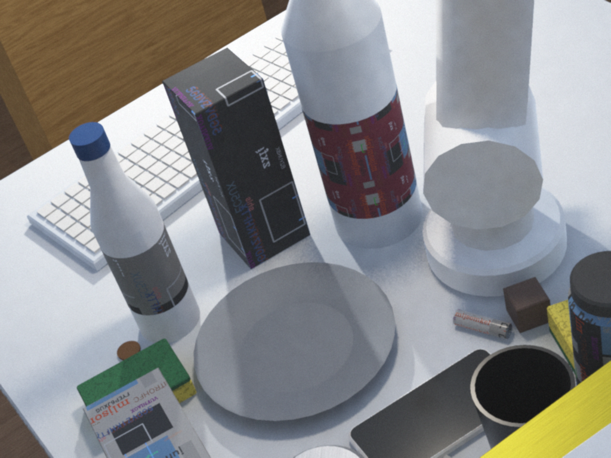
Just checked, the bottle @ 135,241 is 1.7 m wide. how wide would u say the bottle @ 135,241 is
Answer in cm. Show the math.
1.7 m can't be right, so I'll go by the picture.
Distance from the camera ≈ 99.5 cm
Endpoints: (100, 246), (161, 217)
Apparent size = √((161 - 100)² + (246 - 217)²) = 68 px
Focal length ≈ 1140 px
Real size = distance from the camera × apparent size / focal length = 99.5 × 68 / 1140 = 5.9 cm
